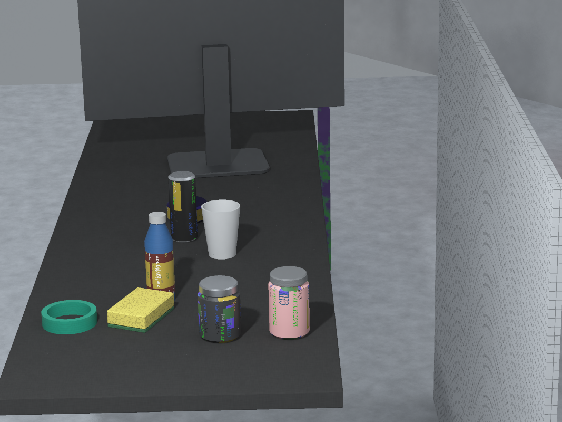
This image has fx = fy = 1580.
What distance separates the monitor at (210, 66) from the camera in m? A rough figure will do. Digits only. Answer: 3.5
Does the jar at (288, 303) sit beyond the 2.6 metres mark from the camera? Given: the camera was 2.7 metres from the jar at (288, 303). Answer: yes
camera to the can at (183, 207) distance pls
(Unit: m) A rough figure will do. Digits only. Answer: 3.2
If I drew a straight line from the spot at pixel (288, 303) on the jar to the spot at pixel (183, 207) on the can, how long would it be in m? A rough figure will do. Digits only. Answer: 0.5
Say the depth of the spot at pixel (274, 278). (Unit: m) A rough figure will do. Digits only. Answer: 2.7
